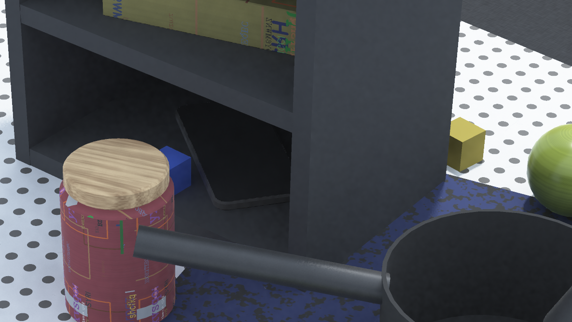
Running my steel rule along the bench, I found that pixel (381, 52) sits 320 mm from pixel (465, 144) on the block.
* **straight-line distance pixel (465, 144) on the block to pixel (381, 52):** 320 mm.
